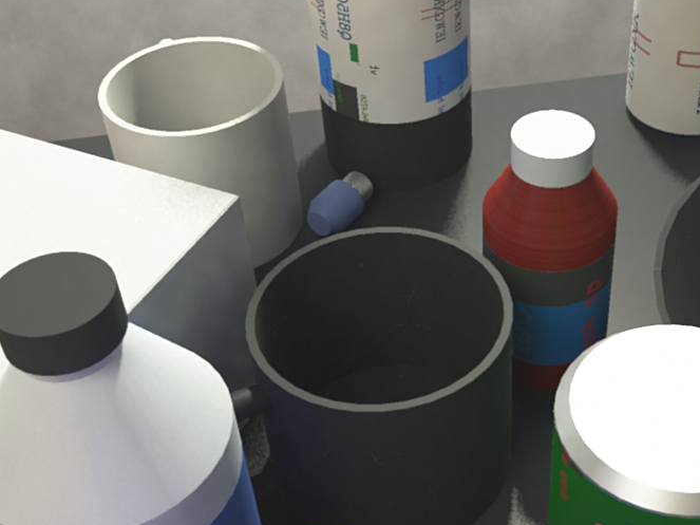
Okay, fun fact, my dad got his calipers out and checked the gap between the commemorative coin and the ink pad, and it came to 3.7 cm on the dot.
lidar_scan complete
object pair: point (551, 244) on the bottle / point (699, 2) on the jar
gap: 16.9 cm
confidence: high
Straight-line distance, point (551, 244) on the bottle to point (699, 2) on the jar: 16.9 cm.
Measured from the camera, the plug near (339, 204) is 48.2 cm away.
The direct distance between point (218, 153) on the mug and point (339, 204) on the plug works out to 6.4 cm.
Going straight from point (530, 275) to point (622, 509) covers 14 cm.
